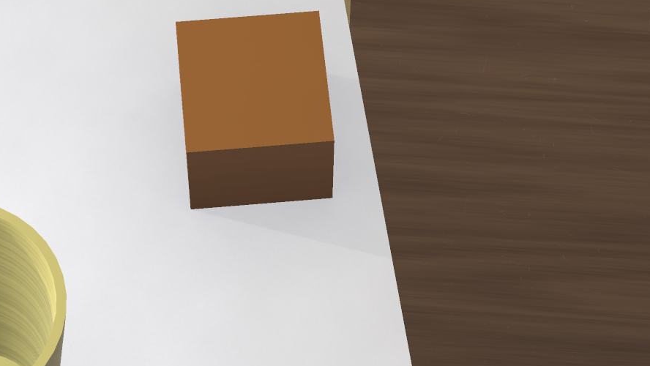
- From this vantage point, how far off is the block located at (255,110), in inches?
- 30.2 inches
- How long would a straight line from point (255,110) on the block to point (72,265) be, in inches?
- 3.2 inches
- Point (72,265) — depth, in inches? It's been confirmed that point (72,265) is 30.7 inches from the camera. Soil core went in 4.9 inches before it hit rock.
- 30.7 inches
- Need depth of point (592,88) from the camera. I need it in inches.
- 56.9 inches
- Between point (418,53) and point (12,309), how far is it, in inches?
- 28.3 inches
